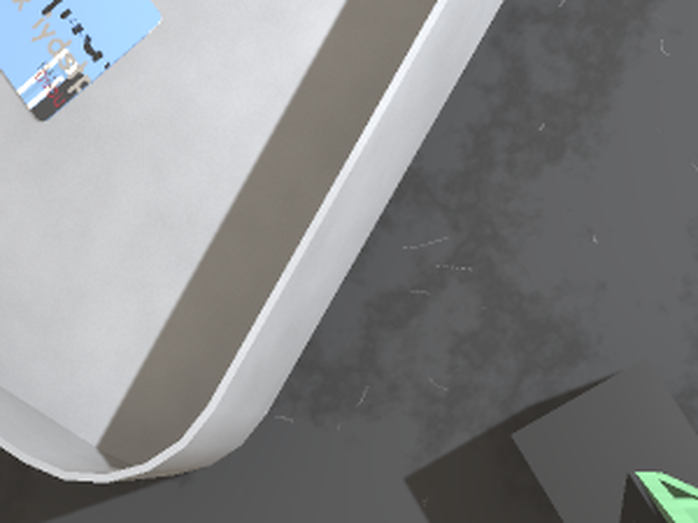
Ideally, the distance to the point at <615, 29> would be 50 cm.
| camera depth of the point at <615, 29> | 34.1 cm |
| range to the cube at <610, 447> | 28.3 cm |
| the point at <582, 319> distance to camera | 32.9 cm |
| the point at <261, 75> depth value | 35.4 cm |
